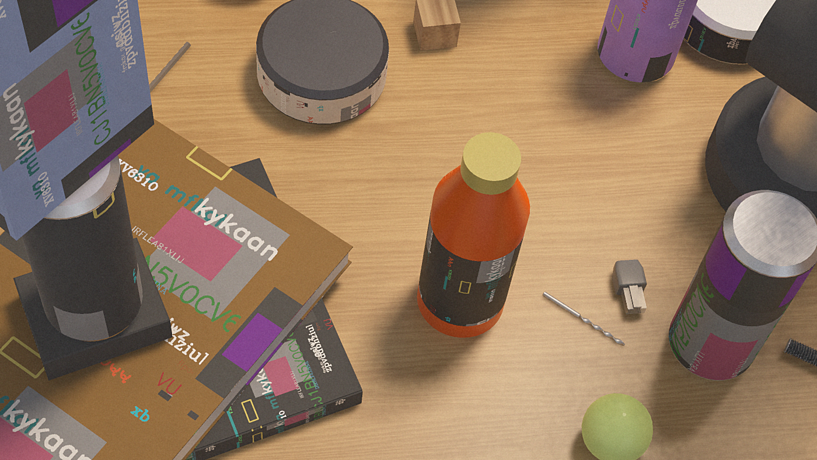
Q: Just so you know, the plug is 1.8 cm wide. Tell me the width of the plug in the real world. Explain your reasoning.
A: True size = 1.8 cm (given)
No estimate is needed, so the answer is 1.8 cm.
